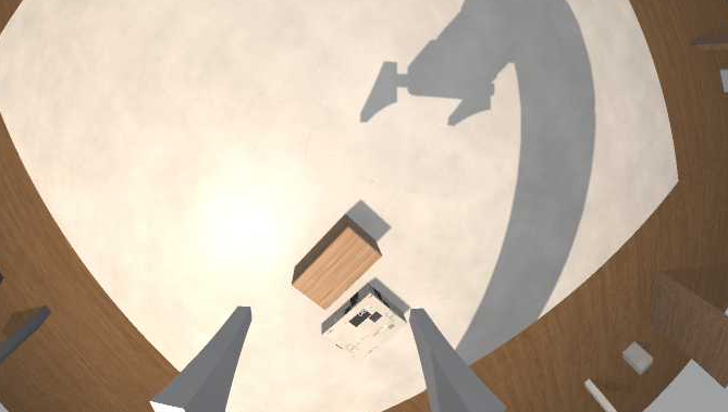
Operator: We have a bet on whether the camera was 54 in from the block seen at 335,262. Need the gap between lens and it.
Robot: 12.7 in
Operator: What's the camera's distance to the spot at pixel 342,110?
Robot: 13 in
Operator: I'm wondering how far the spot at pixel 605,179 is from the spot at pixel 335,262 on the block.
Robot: 17 in
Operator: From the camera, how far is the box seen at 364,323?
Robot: 14.6 in
